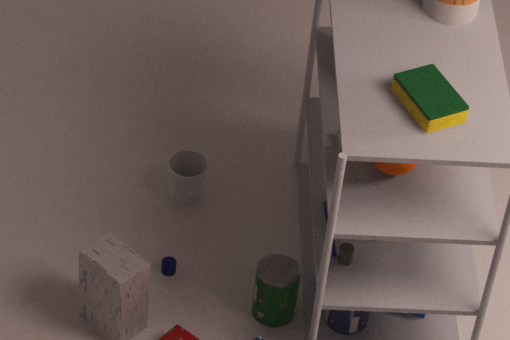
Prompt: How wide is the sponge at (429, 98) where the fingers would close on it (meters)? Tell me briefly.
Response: I'd put it at 0.08 meters.

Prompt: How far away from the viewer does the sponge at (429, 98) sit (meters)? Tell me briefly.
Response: The camera is 2.41 meters from the sponge at (429, 98).

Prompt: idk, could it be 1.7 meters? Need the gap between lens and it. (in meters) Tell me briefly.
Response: It's roughly 2.41 meters from the lens.

